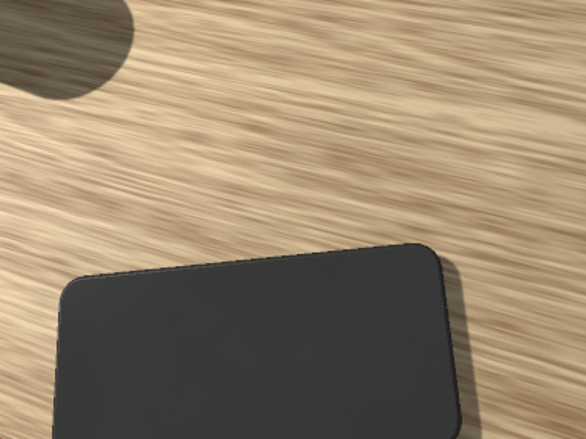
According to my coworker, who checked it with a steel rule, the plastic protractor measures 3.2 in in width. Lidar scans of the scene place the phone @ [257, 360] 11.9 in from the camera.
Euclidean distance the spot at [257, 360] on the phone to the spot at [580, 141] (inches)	8.1
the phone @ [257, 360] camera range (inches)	11.9
